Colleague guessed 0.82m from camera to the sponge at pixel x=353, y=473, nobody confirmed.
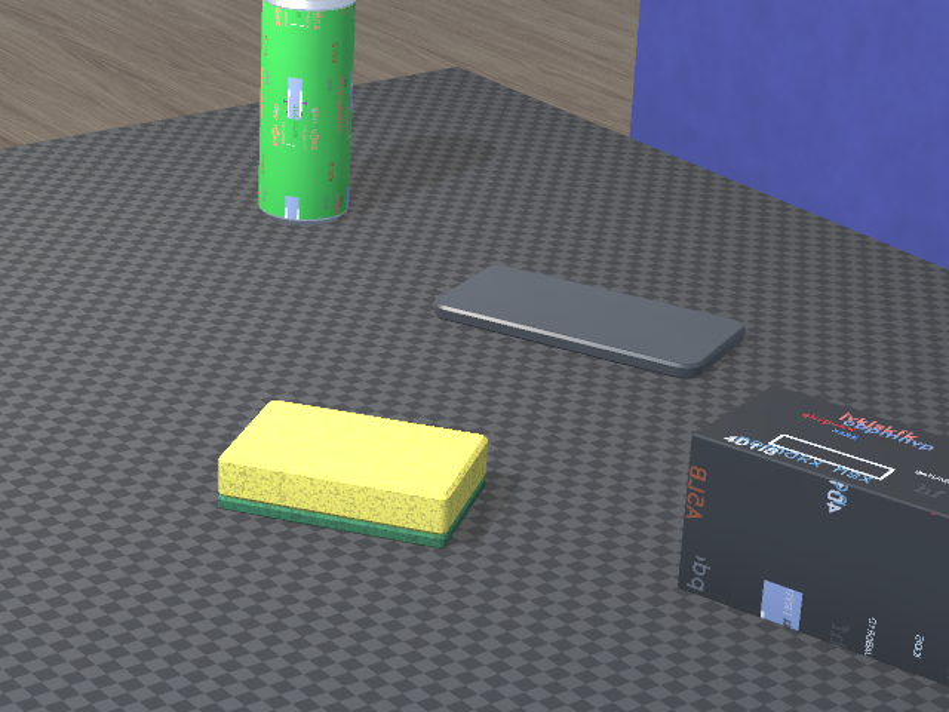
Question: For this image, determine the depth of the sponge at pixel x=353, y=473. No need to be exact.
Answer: The depth is 1.12m.

